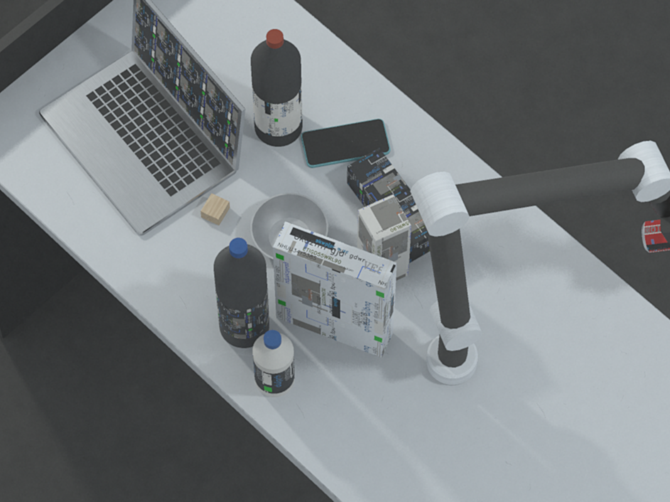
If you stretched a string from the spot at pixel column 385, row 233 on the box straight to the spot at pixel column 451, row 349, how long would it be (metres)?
about 0.23 metres
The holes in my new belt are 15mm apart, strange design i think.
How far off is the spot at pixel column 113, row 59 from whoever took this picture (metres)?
about 4.5 metres
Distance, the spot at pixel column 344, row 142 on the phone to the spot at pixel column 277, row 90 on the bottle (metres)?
about 0.23 metres
